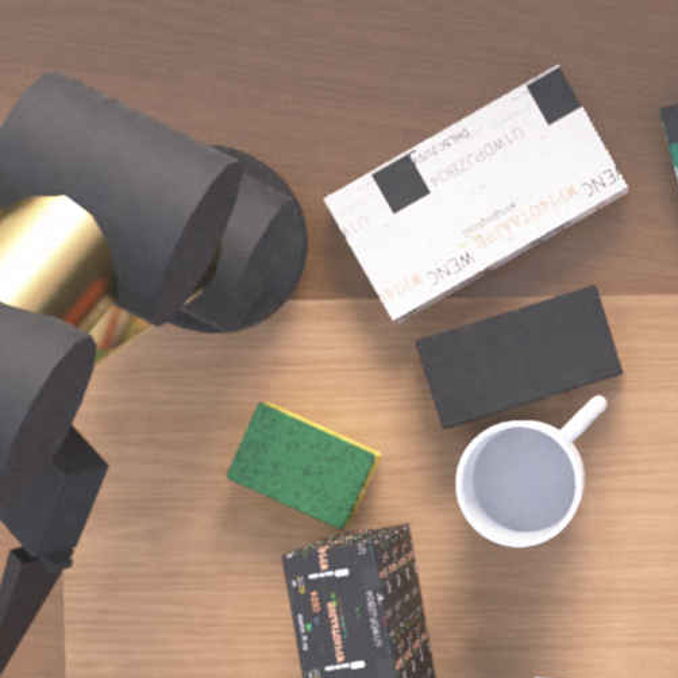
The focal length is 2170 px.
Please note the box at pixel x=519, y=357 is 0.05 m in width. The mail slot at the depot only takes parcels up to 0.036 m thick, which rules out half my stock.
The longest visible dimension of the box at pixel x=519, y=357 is 0.1 m.
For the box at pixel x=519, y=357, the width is 0.05 m.
